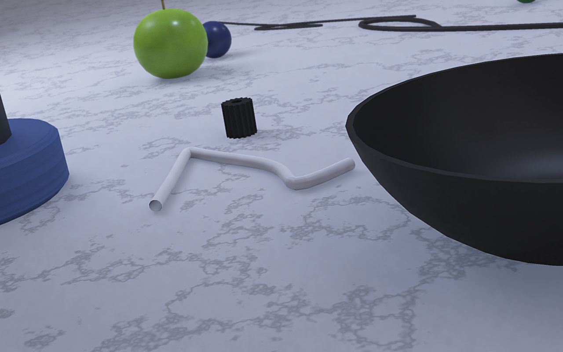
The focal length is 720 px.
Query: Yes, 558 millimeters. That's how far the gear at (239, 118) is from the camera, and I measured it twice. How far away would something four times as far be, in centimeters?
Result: 223.2
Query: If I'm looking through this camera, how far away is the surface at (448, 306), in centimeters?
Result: 29.4
